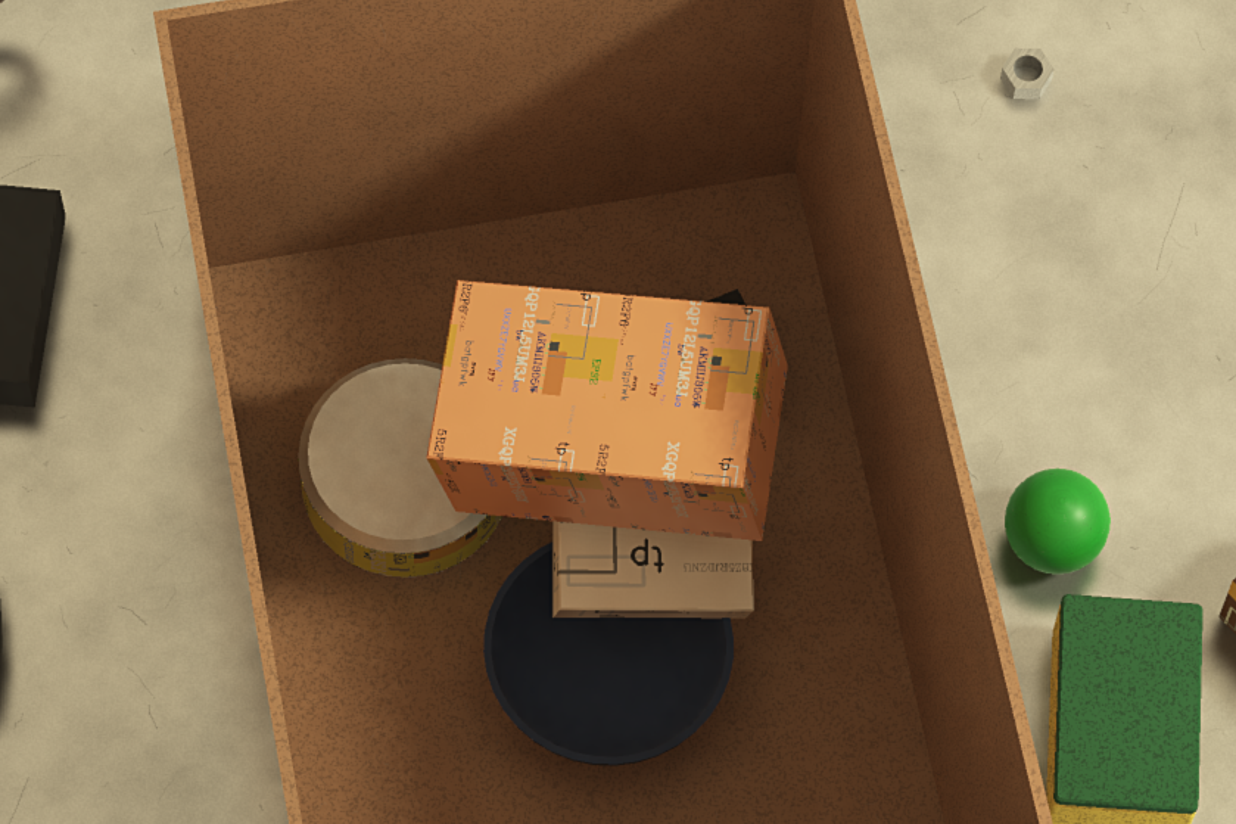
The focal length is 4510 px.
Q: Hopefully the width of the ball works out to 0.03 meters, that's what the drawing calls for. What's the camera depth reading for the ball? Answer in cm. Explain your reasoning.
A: True size ≈ 4.2 cm
Edge pixels: (1005, 521), (1110, 521)
Size in the image = 1110 − 1005 = 105 px
Distance = focal length × true size / size in the image = 4510 × 4.2 / 105 = 180.4 cm
